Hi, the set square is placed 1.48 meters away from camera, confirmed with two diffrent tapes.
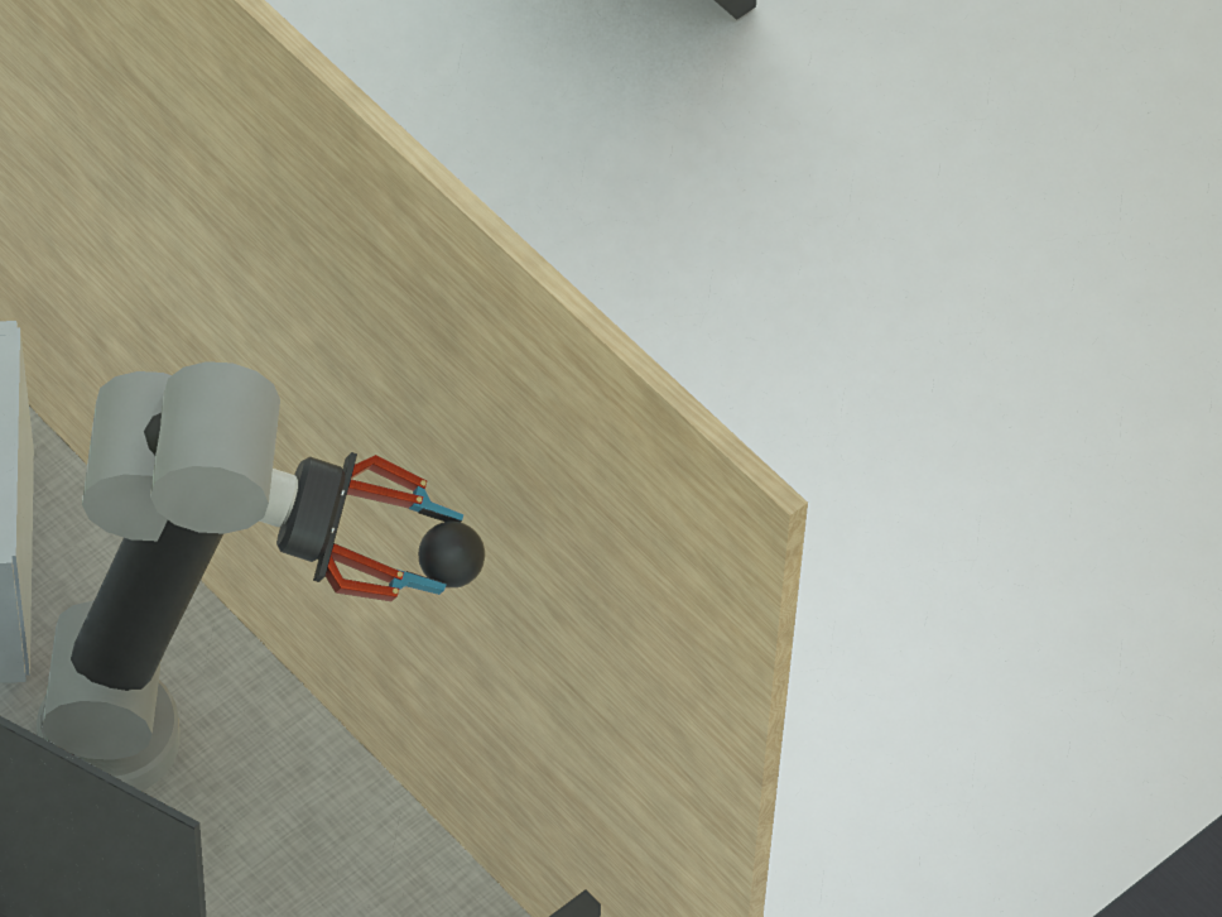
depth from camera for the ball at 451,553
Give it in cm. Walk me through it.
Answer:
Physical size ≈ 5.5 cm
Endpoints: (418, 555), (484, 555)
Apparent size = 484 - 418 = 66 px
Focal length ≈ 4970 px
Depth = focal length × physical size / apparent size = 4970 × 5.5 / 66 = 414.2 cm
